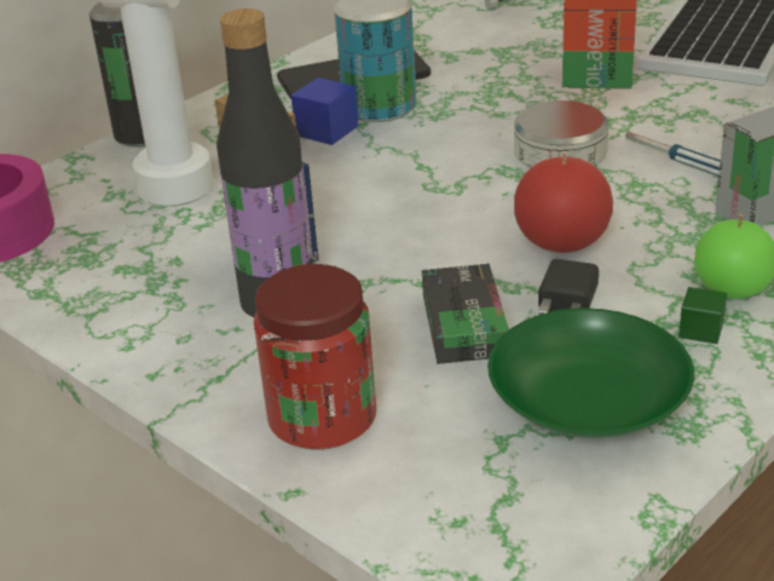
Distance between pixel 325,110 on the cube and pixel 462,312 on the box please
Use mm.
339 millimeters
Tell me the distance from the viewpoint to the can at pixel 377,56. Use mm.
1171 millimeters
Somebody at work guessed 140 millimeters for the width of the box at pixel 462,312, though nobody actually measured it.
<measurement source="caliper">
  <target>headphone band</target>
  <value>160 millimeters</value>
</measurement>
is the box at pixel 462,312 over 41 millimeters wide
Yes
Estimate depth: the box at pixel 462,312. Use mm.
897 millimeters
